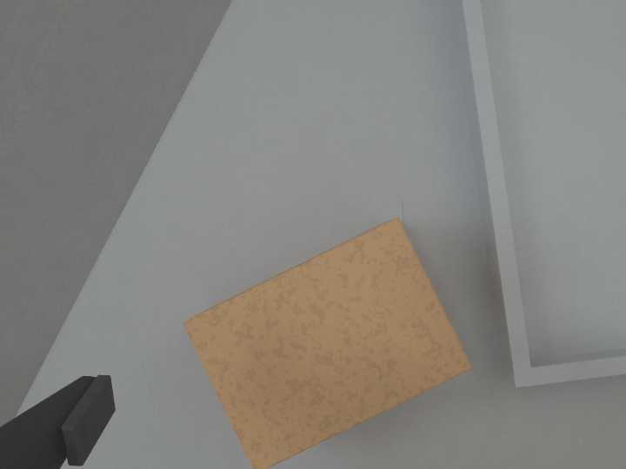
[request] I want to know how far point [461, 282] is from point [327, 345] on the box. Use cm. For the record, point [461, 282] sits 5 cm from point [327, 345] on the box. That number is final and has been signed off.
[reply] 5 cm
